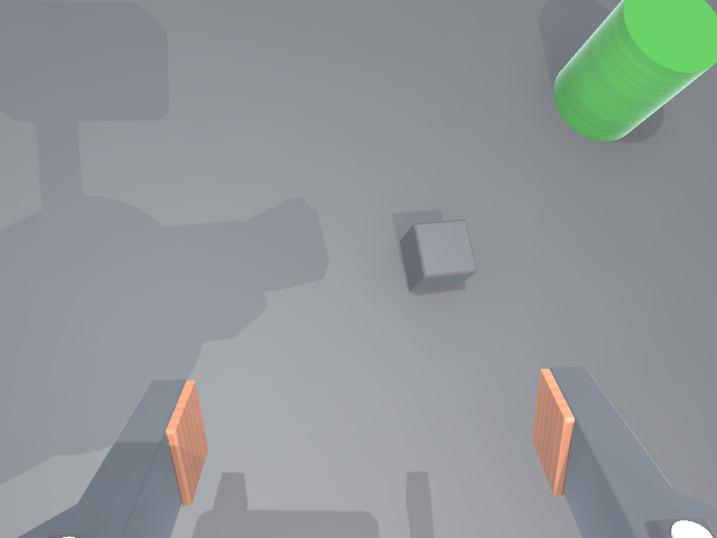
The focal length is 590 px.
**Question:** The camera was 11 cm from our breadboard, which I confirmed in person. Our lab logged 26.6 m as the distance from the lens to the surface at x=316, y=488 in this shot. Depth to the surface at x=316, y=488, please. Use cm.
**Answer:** That 26.6 m doesn't fit this picture. I'd estimate 26.6 cm.

